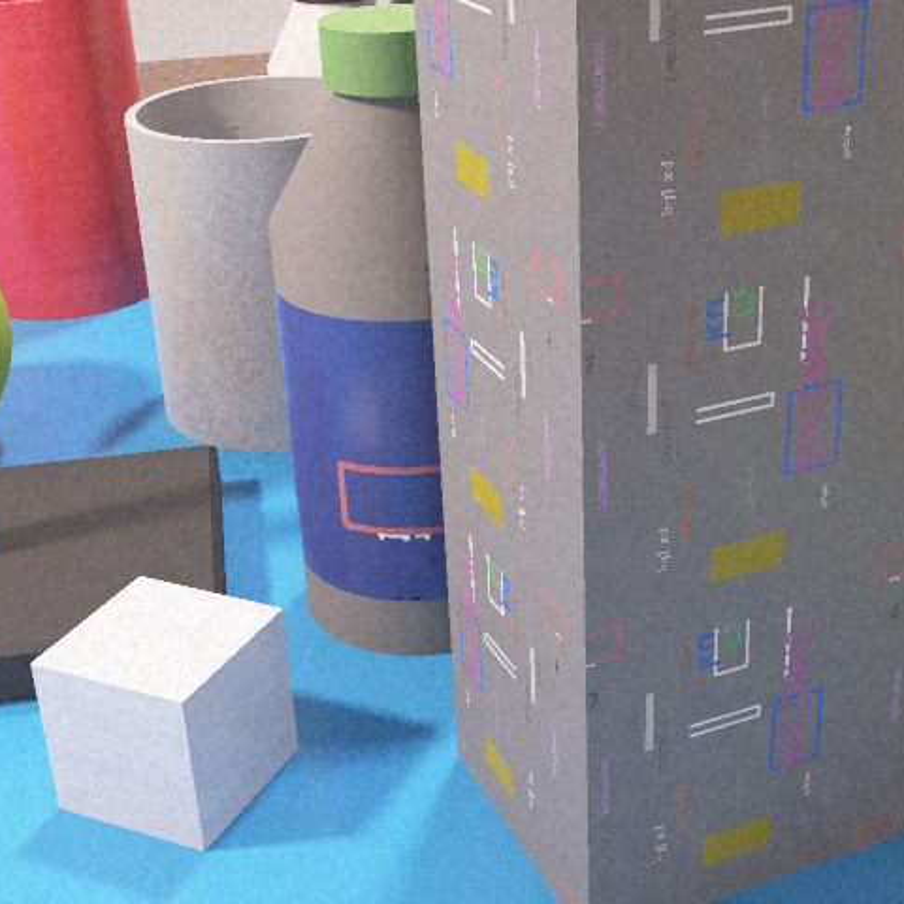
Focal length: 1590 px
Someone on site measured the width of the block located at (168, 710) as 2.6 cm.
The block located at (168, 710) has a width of 2.6 cm.
